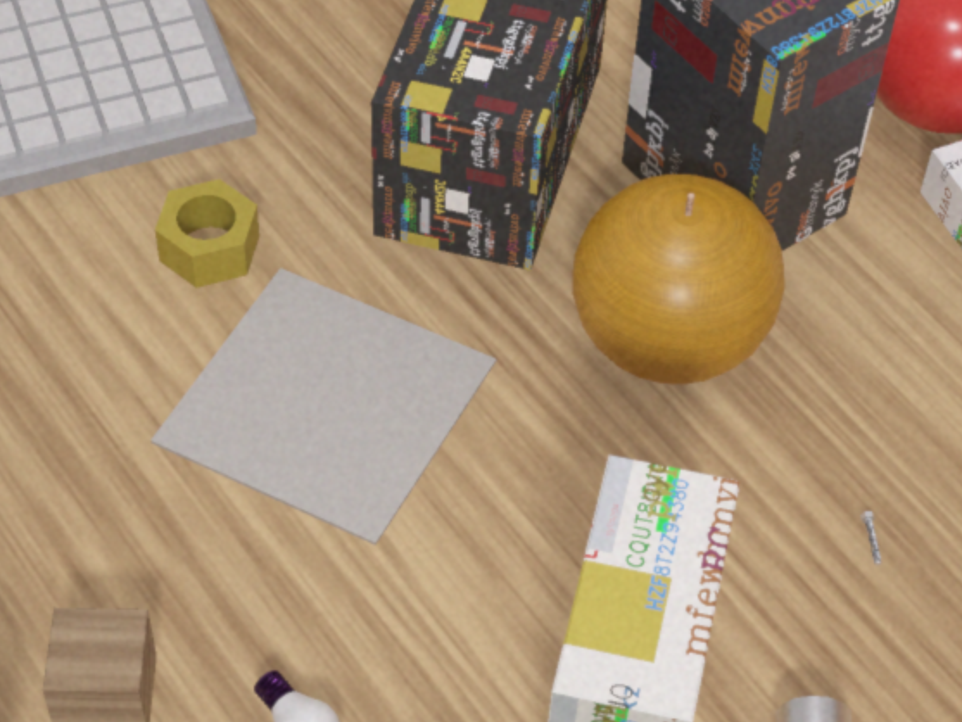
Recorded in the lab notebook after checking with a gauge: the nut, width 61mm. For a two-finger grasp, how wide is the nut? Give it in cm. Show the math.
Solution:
True size ≈ 6.1 cm, as given
There's nothing to calculate: the width is 6.1 cm.
